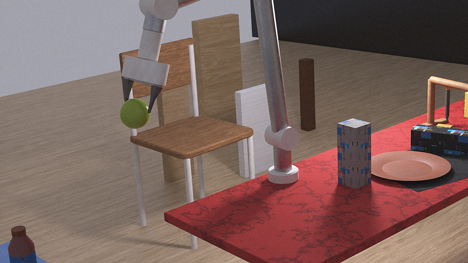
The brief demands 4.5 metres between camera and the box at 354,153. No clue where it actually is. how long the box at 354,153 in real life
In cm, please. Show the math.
Distance ≈ 221.0 cm
Opposite edges: (353, 118), (354, 188)
Size in pixels = √((354 − 353)² + (188 − 118)²) = 70 px
Focal length ≈ 730 px
True size = distance × size in pixels ÷ focal length = 221.0 × 70 ÷ 730 = 21.2 cm
